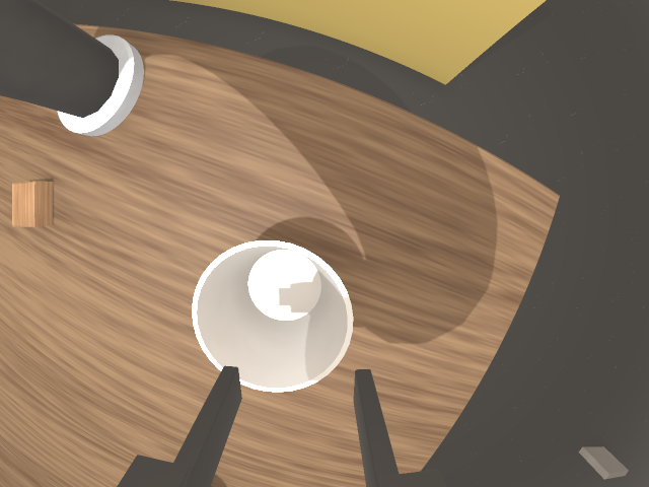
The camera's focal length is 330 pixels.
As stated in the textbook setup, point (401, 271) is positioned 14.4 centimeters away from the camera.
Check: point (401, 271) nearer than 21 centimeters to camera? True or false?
True

